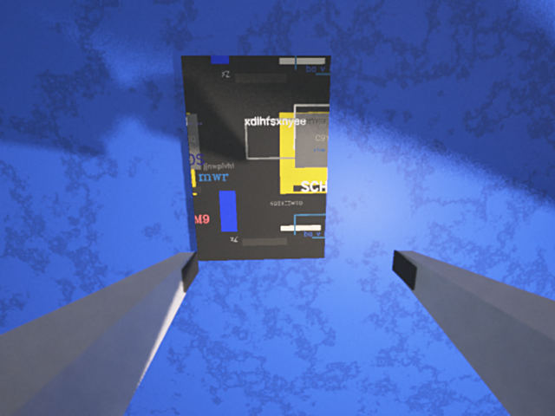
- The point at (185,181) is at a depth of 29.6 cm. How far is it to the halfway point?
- 14.8 cm
